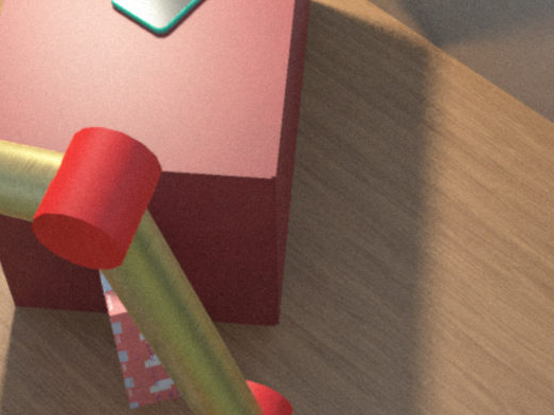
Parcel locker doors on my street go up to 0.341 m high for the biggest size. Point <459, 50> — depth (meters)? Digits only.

1.719

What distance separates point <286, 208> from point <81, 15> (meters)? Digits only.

0.312

